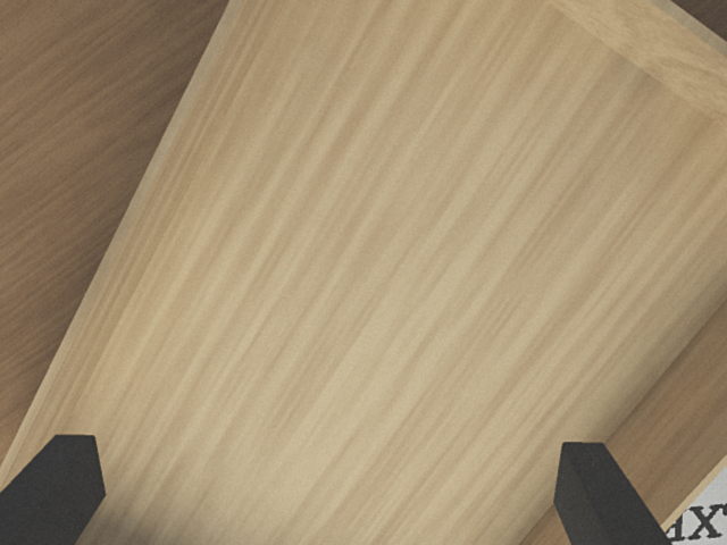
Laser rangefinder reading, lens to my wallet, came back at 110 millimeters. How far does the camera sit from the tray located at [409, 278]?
Around 188 millimeters.
